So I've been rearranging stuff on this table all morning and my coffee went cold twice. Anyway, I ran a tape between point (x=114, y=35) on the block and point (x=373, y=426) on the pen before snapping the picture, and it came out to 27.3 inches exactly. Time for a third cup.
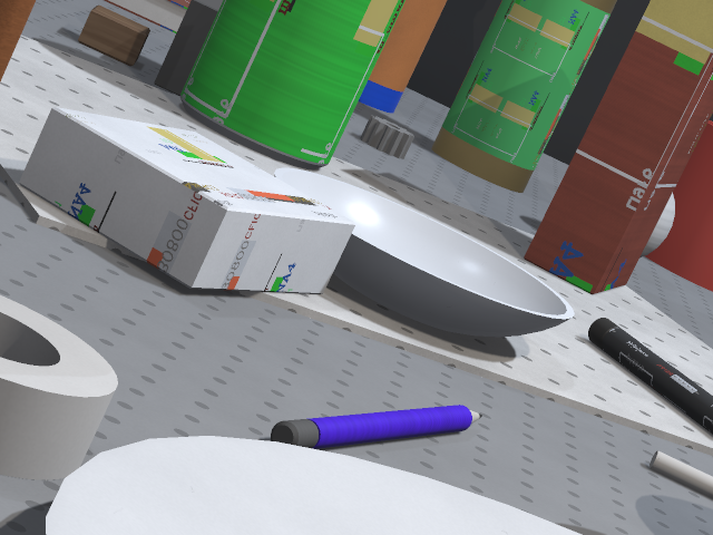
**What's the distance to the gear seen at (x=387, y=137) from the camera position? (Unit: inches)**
62.4 inches

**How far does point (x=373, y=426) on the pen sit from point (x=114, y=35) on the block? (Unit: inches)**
27.3 inches

